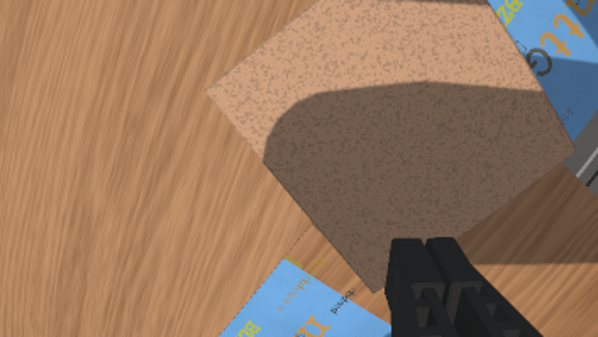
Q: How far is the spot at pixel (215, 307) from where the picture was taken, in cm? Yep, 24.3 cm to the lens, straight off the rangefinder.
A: 24.3 cm
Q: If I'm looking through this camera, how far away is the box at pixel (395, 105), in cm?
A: 13.7 cm
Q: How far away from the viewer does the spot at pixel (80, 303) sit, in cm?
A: 24.8 cm
